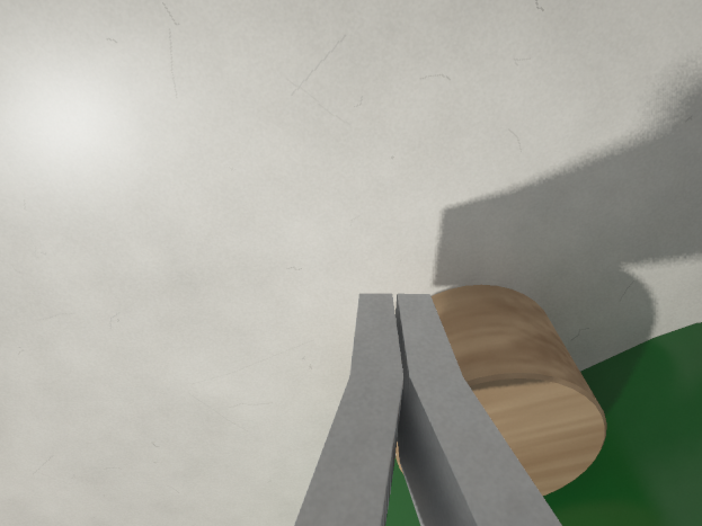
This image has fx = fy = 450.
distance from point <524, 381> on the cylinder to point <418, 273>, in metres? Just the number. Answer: 0.04
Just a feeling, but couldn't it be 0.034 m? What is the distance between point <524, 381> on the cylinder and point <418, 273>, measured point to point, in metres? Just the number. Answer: 0.04
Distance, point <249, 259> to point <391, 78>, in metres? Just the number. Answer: 0.059
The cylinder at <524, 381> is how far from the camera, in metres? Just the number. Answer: 0.097
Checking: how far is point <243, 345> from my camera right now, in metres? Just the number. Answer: 0.139
